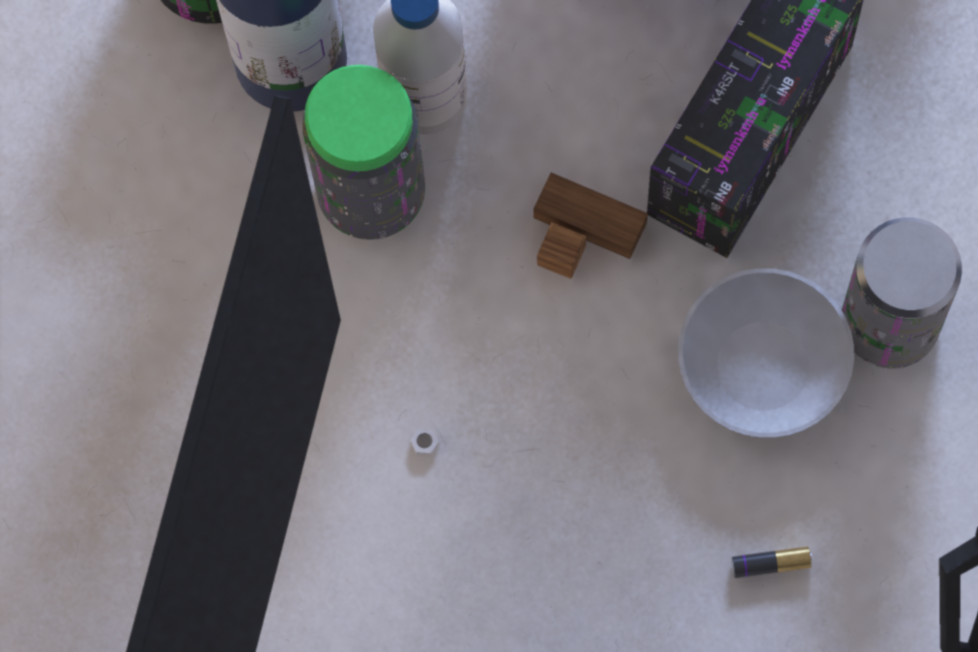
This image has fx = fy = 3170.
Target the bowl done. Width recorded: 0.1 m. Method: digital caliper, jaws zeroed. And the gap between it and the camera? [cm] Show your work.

Real span = 10.0 cm, as given
Opposite edges: (678, 353), (853, 353)
Span in pixels = 853 − 678 = 175 px
Distance = focal length × real span / span in pixels = 3170 × 10.0 / 175 = 181.1 cm
